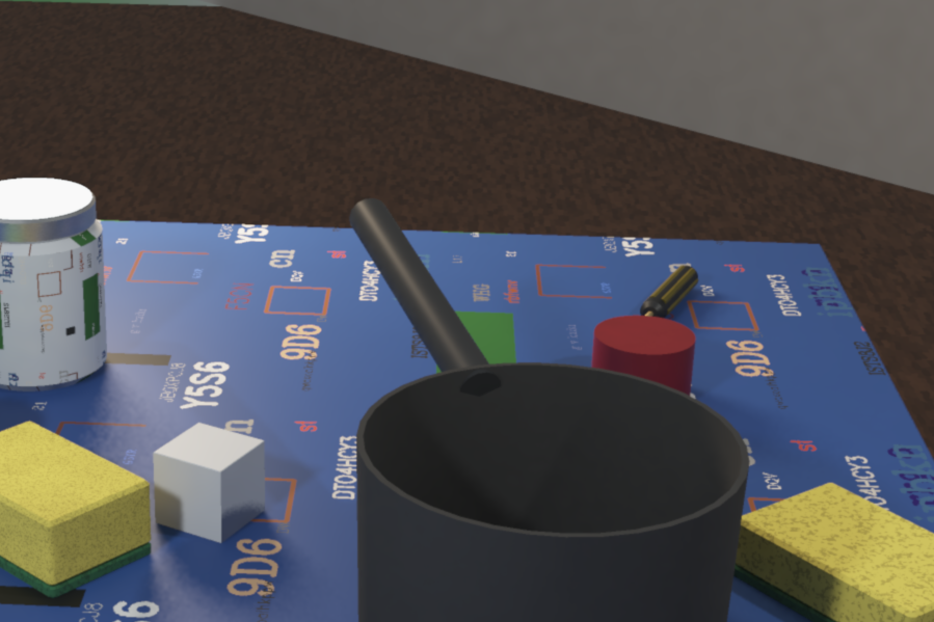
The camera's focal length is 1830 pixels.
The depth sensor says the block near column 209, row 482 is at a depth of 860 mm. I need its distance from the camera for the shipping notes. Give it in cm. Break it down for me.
Distance ≈ 86.0 cm (your figure)
Answer: 86.0 cm
